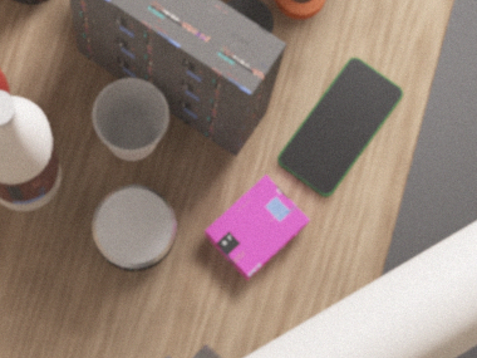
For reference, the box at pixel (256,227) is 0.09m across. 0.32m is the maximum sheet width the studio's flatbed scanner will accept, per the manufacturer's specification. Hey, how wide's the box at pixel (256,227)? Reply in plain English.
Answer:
0.09m wide.
